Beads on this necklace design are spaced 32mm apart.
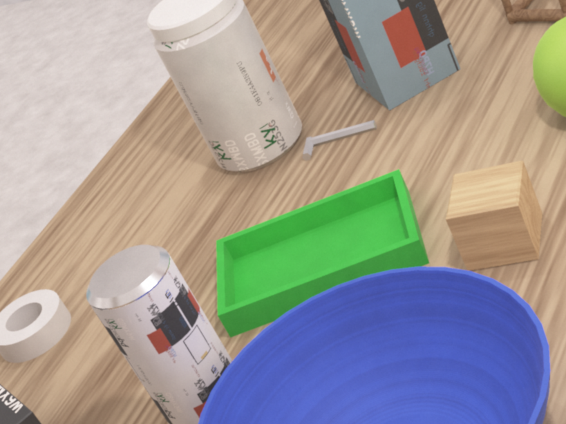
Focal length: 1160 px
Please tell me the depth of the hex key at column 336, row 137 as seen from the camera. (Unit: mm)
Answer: Maybe 950mm.
